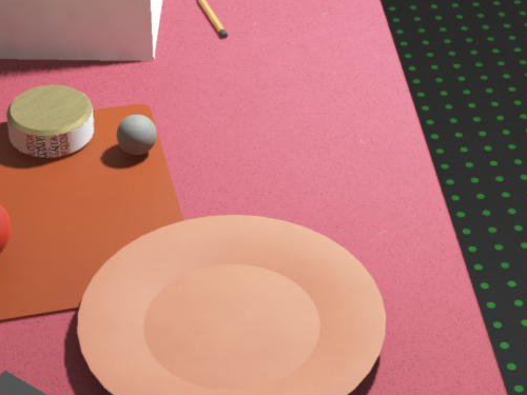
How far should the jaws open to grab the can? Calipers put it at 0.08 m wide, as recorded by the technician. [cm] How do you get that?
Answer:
True size ~ 8.0 cm (given)
No estimate is needed, so the answer is 8.0 cm.
